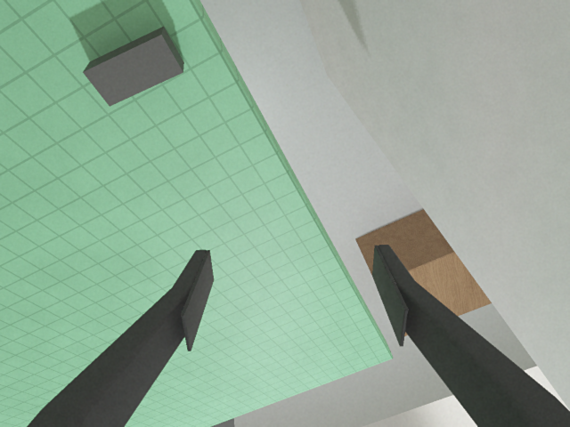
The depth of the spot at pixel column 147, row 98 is 20.7 cm.
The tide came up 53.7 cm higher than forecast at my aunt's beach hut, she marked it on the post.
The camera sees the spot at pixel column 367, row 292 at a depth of 211.4 cm.
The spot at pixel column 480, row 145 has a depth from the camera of 33 cm.
